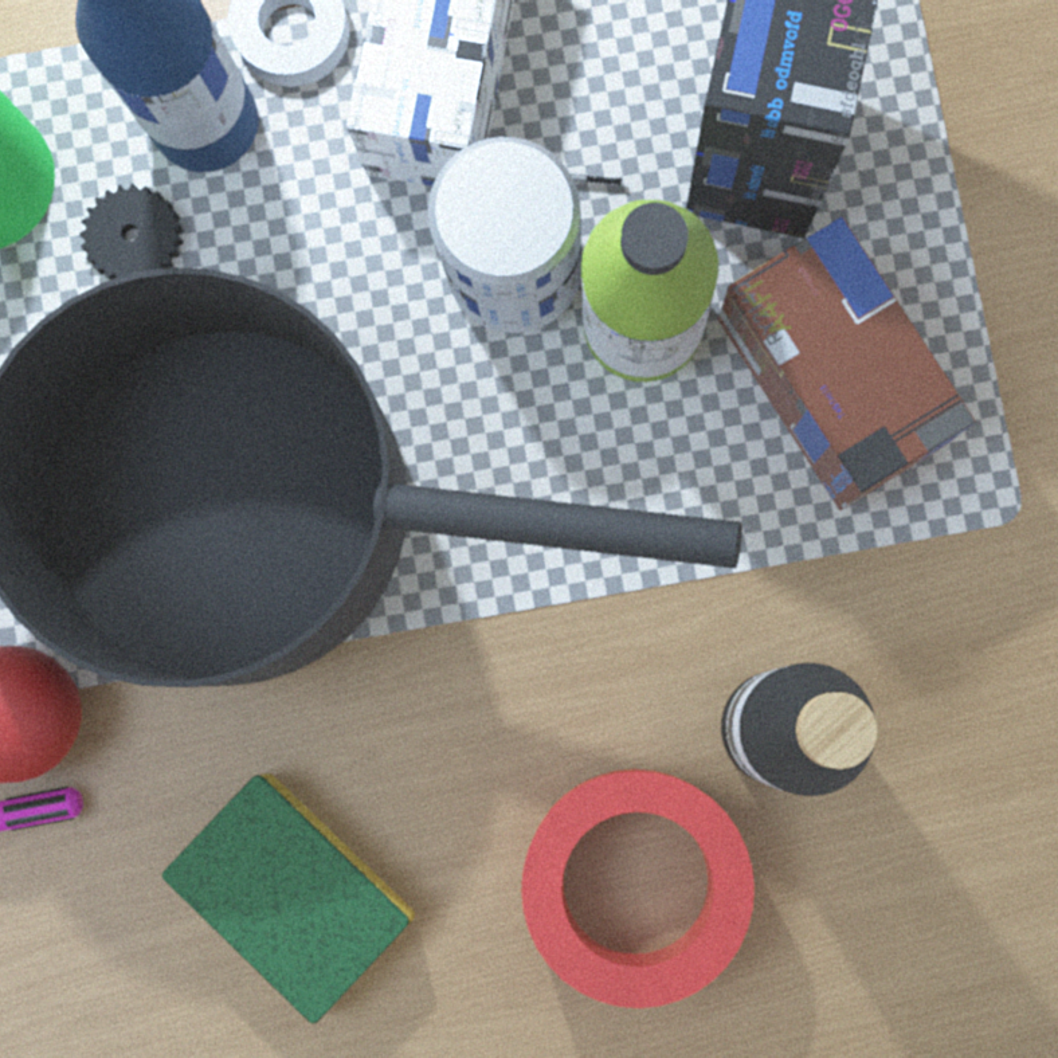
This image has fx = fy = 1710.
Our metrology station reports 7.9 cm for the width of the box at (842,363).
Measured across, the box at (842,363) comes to 7.9 cm.
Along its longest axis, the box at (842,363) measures 11.6 cm.
